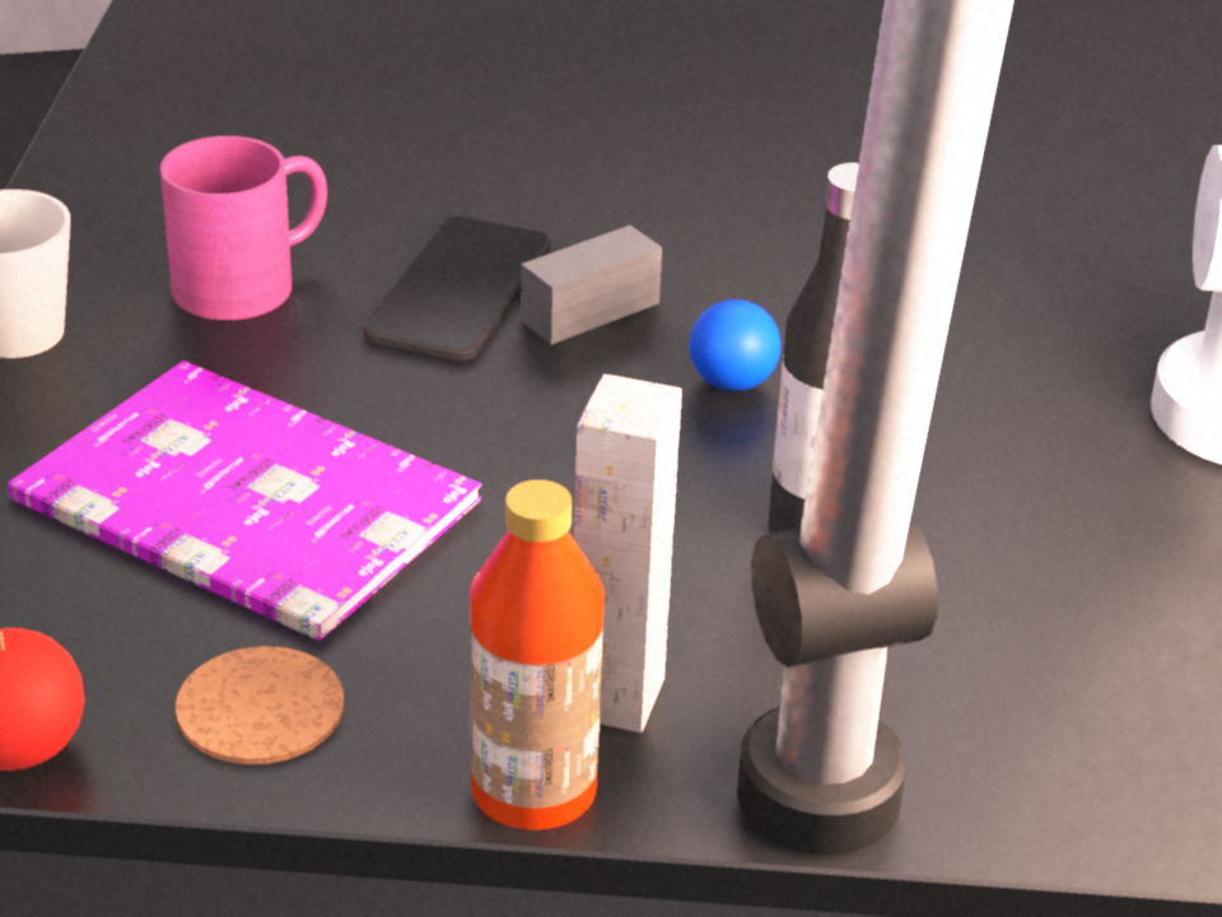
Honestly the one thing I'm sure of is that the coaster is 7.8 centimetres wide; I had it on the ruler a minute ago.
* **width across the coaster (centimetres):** 7.8
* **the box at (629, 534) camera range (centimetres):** 103.9
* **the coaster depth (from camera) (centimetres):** 110.8
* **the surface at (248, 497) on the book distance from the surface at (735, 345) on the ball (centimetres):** 28.1
